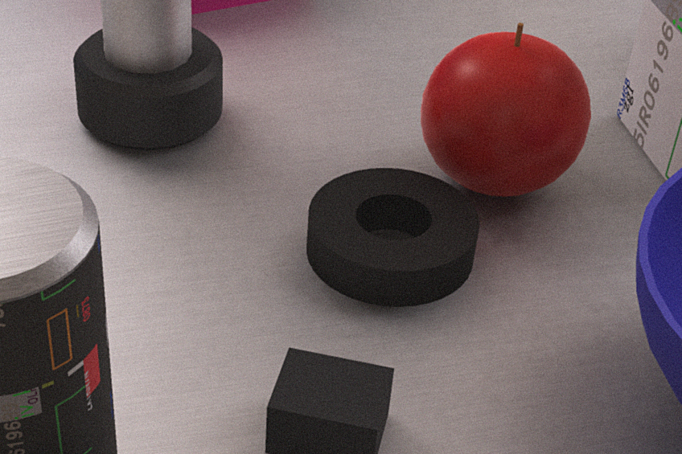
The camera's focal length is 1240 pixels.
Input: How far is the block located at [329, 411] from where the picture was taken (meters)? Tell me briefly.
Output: About 0.427 m from the camera.
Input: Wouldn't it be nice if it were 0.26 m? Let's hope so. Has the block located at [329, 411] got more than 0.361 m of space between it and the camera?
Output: yep
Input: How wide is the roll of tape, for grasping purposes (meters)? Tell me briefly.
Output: Roughly 0.069 m.
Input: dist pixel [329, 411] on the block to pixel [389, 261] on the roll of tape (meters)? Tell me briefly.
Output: Somewhere around 0.093 m.
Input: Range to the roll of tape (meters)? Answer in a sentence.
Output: That's 0.497 m.
